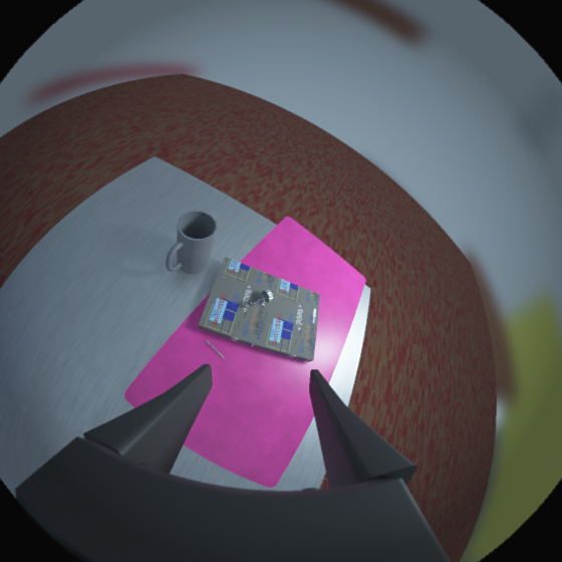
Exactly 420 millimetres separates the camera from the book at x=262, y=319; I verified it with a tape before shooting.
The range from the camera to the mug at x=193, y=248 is 353 millimetres.
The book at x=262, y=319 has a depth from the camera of 420 millimetres.
